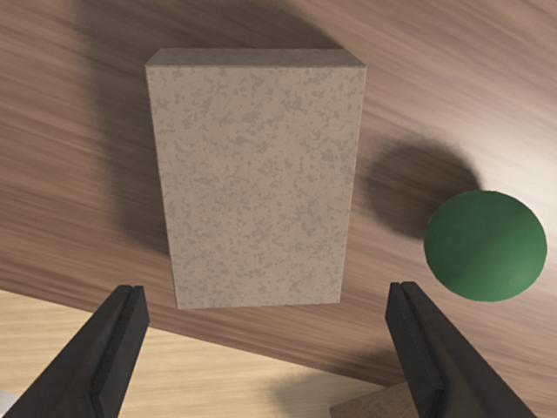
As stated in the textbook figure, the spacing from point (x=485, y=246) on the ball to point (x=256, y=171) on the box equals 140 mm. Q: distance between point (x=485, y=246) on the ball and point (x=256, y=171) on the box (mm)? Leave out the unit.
140

